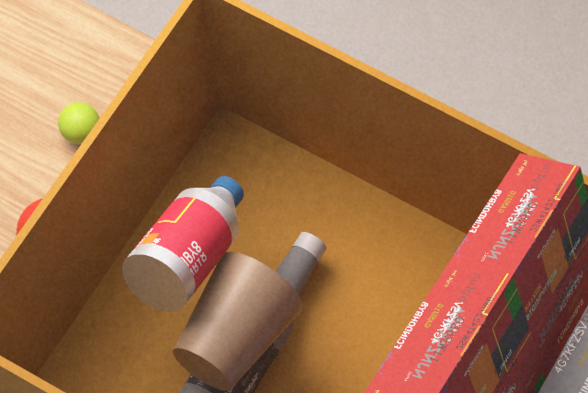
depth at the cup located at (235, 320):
1.42 m
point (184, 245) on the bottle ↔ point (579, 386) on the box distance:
0.36 m
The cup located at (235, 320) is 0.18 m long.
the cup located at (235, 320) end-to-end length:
0.18 m
